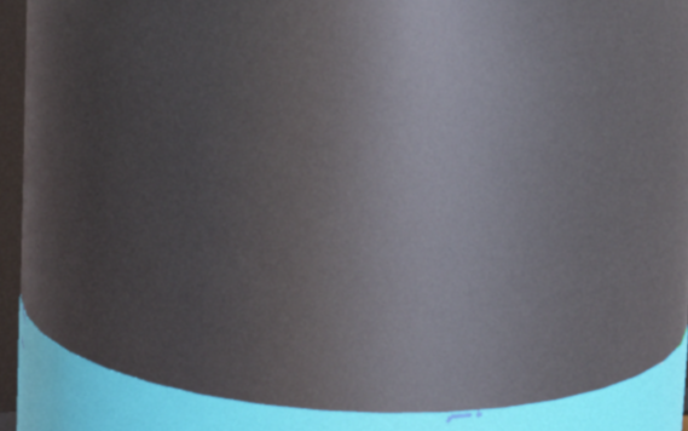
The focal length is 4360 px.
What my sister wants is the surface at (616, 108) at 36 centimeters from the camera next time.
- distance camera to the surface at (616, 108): 46 centimeters
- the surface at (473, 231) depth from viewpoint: 46 centimeters
